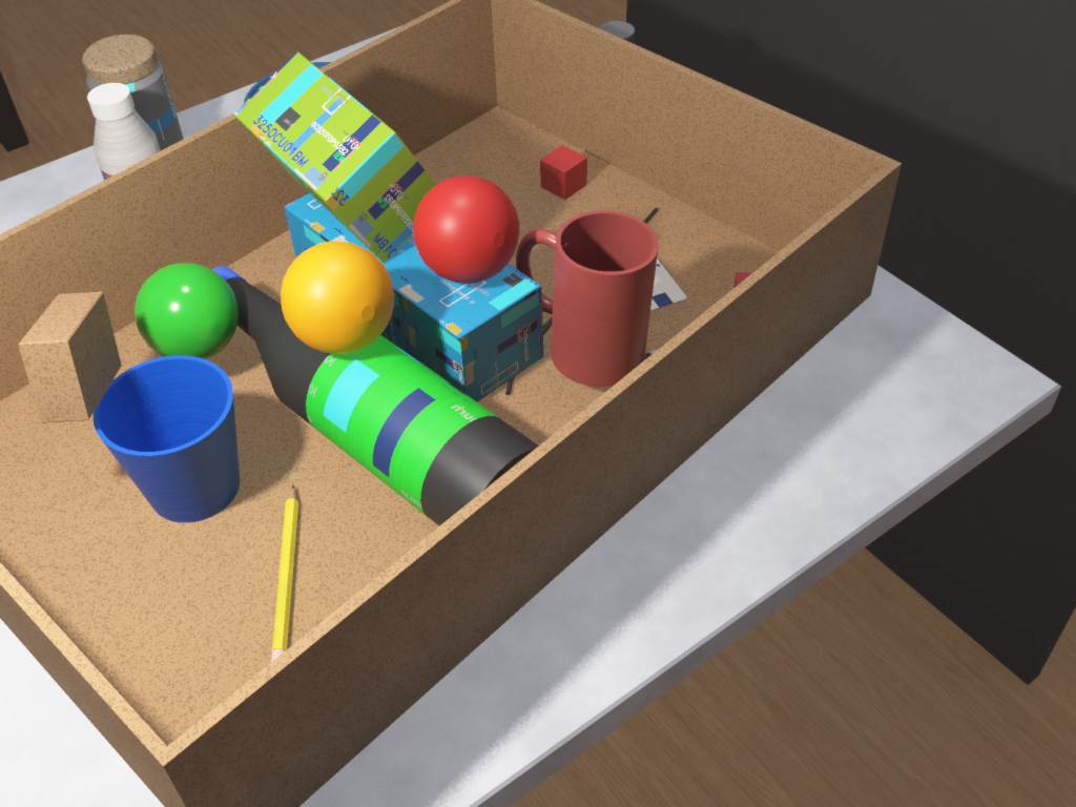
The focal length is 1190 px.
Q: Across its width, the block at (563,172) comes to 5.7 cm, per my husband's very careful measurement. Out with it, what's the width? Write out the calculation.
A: Physical size: about 5.7 cm (given)
No estimate is needed, so the answer is 5.7 cm.
